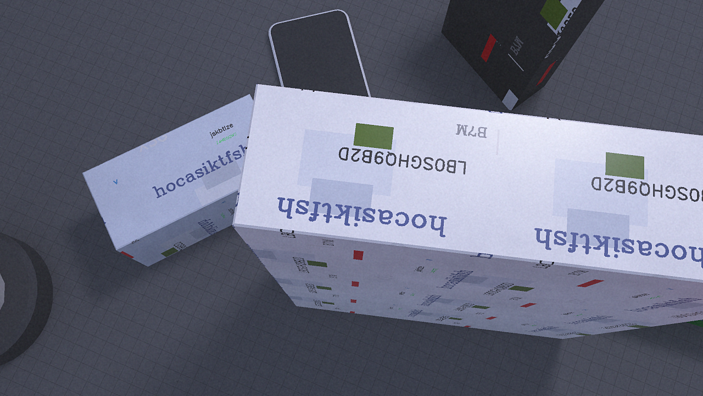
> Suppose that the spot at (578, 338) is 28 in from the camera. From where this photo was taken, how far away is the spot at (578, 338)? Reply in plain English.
The camera sees the spot at (578, 338) at a depth of 28 in.
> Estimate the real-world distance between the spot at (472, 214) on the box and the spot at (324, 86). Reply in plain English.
Straight-line distance, the spot at (472, 214) on the box to the spot at (324, 86): 19 in.
